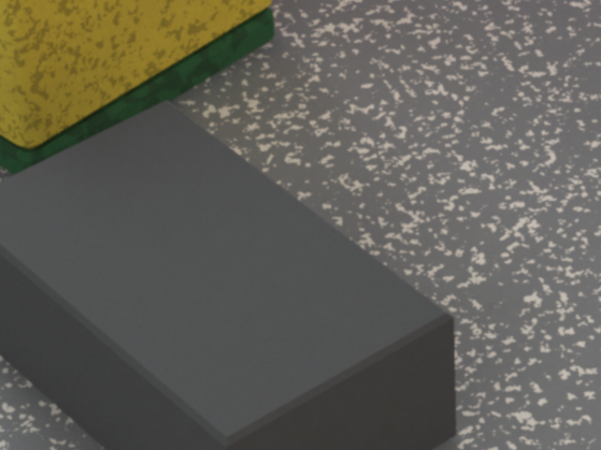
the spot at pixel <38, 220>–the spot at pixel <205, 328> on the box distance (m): 0.035
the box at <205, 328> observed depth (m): 0.419
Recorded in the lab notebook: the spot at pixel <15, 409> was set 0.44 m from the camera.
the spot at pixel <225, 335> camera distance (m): 0.414
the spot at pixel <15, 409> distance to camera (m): 0.44
